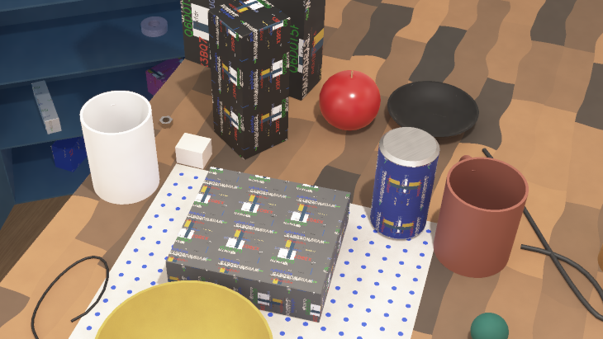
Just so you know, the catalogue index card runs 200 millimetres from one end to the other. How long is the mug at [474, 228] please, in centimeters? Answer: 13.4 centimeters.
